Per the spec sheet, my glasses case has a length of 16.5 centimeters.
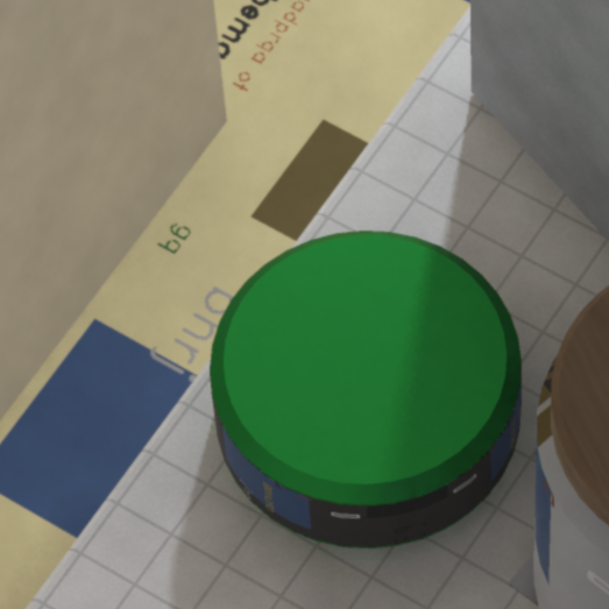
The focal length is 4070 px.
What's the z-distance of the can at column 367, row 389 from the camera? About 110 centimeters
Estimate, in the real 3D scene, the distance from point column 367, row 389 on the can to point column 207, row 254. About 80.6 centimeters
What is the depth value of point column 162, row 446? About 113.4 centimeters
